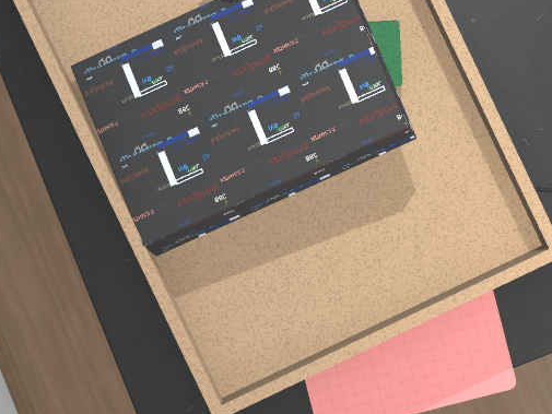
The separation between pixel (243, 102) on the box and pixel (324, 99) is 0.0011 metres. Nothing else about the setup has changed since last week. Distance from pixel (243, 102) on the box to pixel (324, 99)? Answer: Roughly 0.09 metres. The 0.0011 metres figure must have the wrong number or unit.
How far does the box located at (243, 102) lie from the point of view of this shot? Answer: Roughly 4.59 metres
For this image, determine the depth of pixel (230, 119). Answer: Roughly 4.59 metres
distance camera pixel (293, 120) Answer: Roughly 4.58 metres
